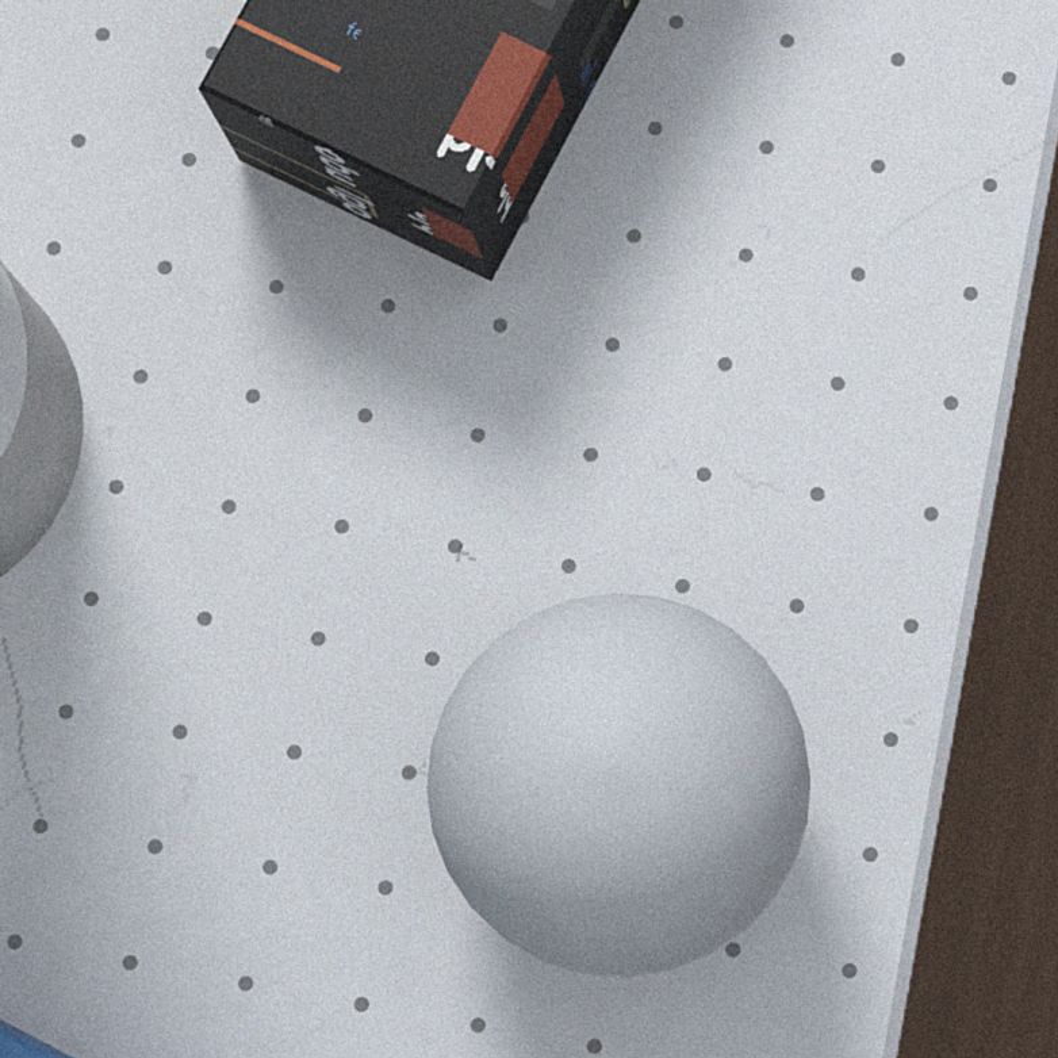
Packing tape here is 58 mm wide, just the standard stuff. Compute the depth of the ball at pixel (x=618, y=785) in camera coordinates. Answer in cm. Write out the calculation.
Physical size ≈ 5.5 cm
Opposite edges: (480, 654), (758, 914)
Size in pixels = √((758 − 480)² + (914 − 654)²) = 381 px
Focal length ≈ 3730 px
Depth = focal length × physical size / size in pixels = 3730 × 5.5 / 381 = 53.8 cm
